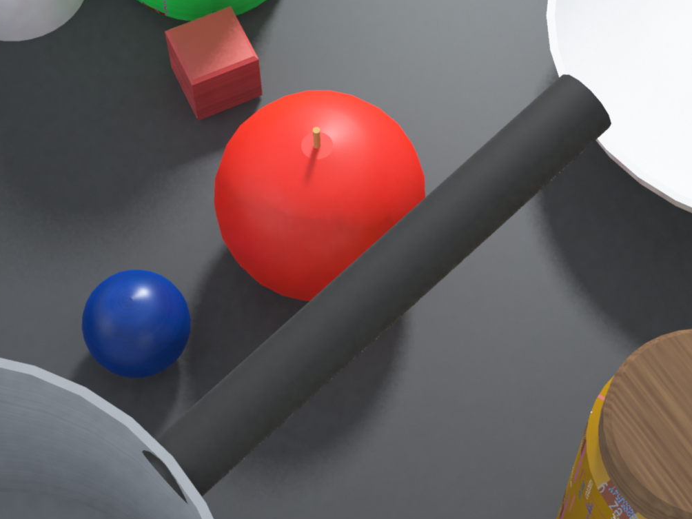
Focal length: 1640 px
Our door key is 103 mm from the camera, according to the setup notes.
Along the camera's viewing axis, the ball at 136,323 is 580 mm out.
